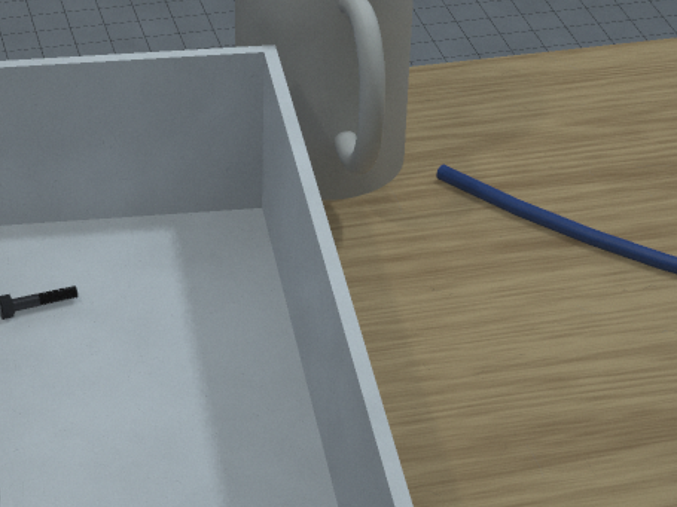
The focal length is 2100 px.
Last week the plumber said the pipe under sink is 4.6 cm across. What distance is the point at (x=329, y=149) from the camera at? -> Roughly 85 cm
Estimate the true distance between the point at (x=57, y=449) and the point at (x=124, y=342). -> Roughly 6.5 cm
